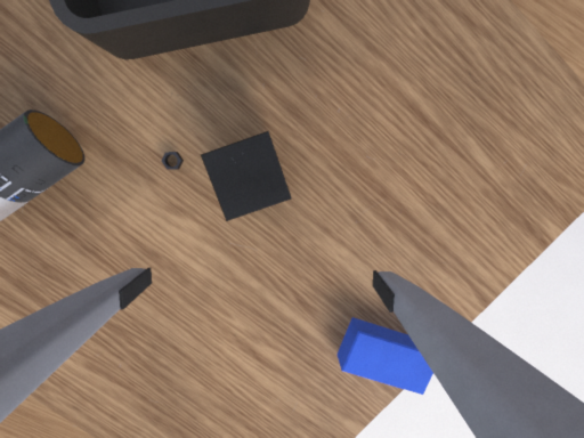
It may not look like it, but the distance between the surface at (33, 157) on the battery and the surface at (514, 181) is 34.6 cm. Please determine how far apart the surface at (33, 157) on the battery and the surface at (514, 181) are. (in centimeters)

34.6

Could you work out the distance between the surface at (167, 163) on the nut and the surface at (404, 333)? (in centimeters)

24.1

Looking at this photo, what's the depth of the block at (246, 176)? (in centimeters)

20.9

